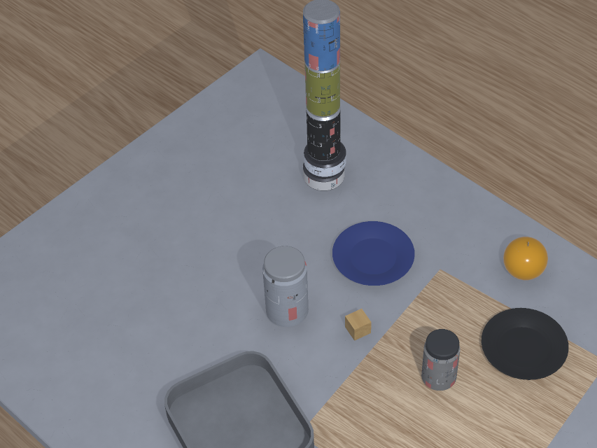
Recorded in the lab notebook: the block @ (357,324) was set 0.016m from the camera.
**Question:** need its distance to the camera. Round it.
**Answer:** That 0.016m doesn't fit this picture. I'd estimate 2.2m.

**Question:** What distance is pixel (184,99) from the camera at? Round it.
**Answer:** 3.6m from the camera.

